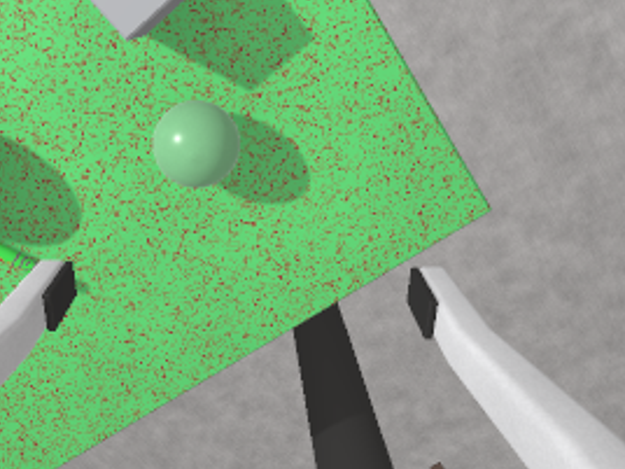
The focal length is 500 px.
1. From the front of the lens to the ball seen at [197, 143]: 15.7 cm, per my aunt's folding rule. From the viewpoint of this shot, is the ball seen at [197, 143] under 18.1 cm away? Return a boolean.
True
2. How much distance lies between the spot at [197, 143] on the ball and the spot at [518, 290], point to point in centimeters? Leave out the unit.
97.4
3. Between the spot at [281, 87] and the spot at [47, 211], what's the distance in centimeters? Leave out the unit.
10.6
